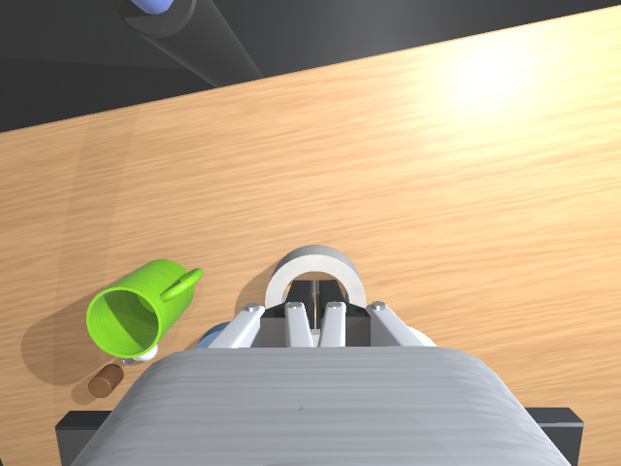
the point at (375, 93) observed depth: 17 inches.
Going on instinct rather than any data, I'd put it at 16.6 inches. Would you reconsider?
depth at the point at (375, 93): 17 inches.
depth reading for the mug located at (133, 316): 17.8 inches.
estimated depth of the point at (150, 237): 18.4 inches.
